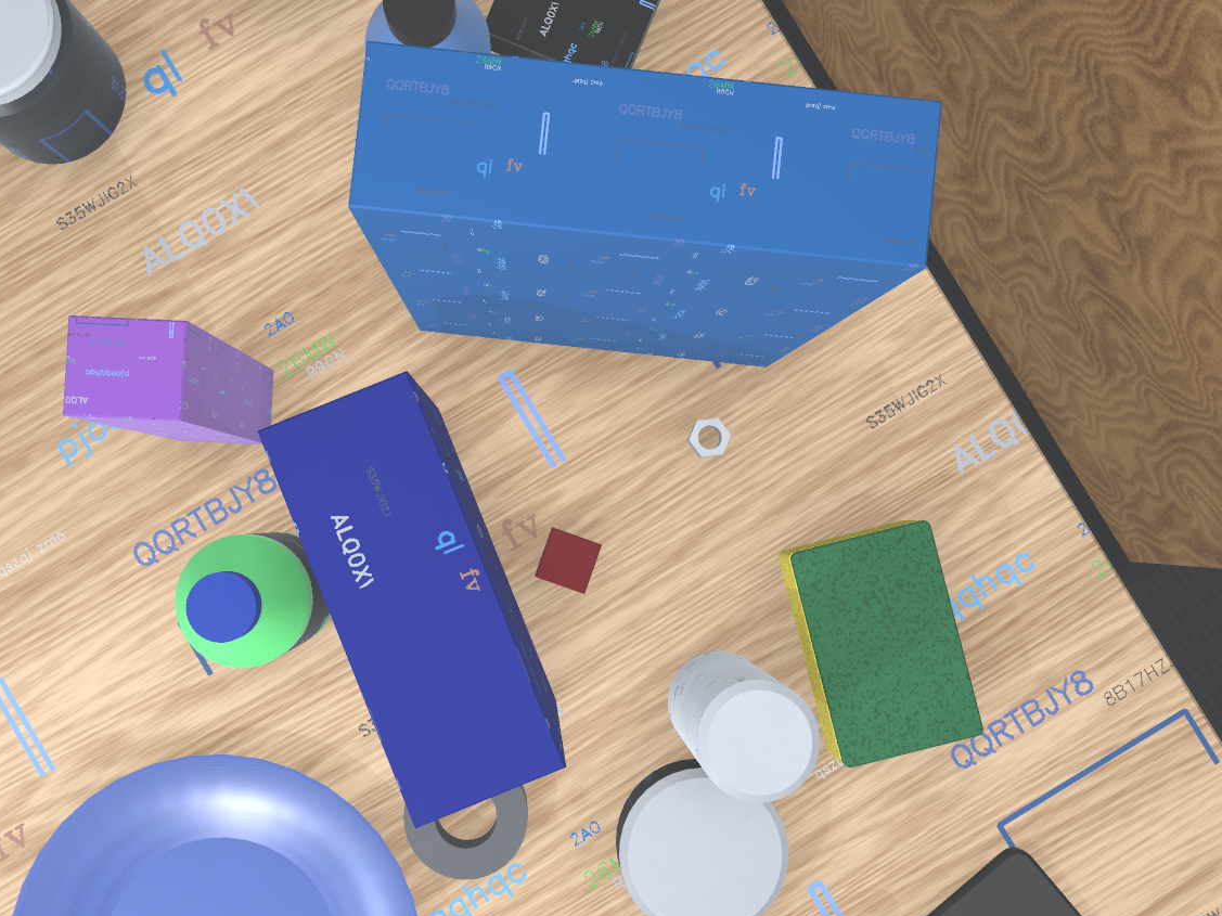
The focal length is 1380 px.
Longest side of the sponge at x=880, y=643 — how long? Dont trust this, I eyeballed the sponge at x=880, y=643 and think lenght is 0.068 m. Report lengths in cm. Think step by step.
Depth ≈ 69.0 cm
Endpoints: (853, 533), (909, 753)
Size in the image = √((909 - 853)² + (753 - 533)²) = 227 px
Actual size = depth × size in the image / focal length = 69.0 × 227 / 1380 = 11.3 cm
